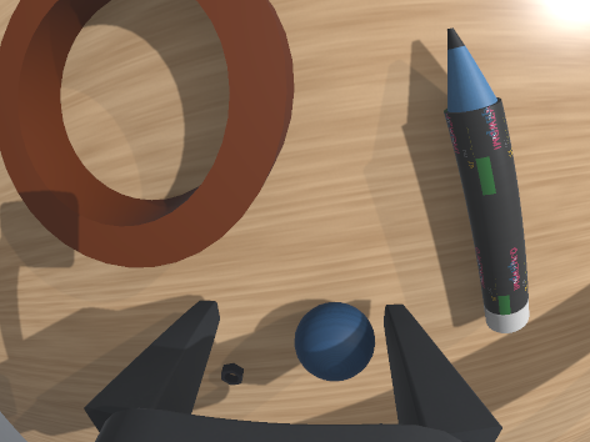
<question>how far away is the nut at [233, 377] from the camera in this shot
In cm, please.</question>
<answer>15.6 cm</answer>
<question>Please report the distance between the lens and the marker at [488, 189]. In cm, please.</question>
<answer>9.6 cm</answer>
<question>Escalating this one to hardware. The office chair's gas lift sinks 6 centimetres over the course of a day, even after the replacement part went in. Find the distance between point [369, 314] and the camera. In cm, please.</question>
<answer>13.8 cm</answer>
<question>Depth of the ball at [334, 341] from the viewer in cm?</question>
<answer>11.2 cm</answer>
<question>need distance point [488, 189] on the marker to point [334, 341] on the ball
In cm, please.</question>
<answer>6.9 cm</answer>
